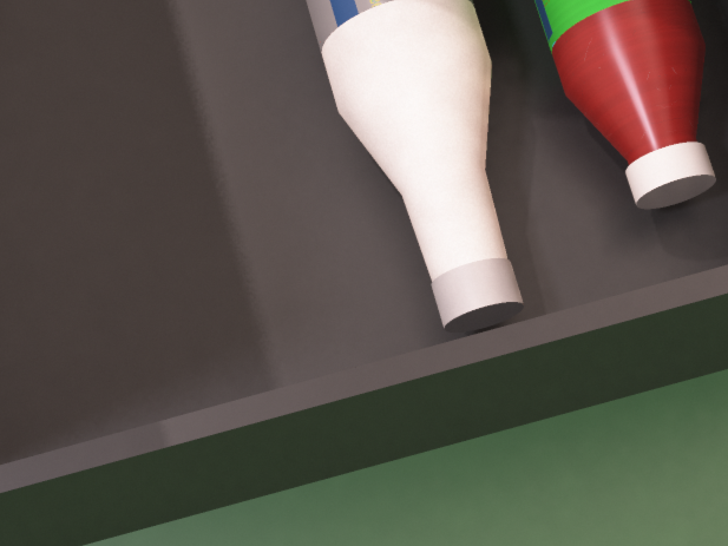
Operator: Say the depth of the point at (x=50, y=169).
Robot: about 74.5 cm
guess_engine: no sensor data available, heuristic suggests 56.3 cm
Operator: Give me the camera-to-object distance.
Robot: about 74.5 cm
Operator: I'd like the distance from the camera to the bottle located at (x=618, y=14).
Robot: about 69.4 cm
